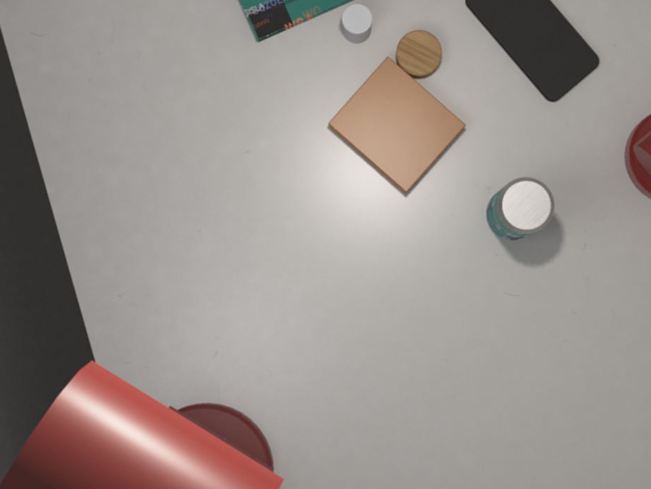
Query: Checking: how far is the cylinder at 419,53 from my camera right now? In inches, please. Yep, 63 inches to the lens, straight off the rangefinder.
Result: The distance from the camera to the cylinder at 419,53 is 63 inches.
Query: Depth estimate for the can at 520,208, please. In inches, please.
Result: The can at 520,208 sits 58 inches from the camera.
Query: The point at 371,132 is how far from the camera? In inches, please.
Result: The point at 371,132 is at a depth of 63 inches.
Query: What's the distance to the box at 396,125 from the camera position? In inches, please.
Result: The distance from the camera to the box at 396,125 is 63 inches.
